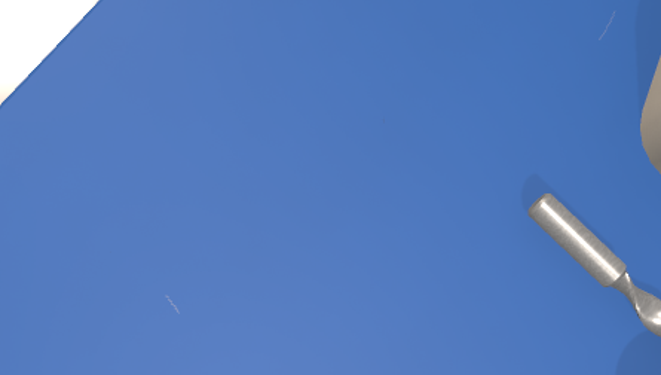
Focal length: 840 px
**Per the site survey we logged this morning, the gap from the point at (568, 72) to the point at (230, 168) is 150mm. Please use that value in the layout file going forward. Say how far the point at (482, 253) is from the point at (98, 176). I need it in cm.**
15.2 centimetres

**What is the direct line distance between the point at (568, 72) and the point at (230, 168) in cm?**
15 centimetres

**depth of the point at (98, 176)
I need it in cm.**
31.5 centimetres

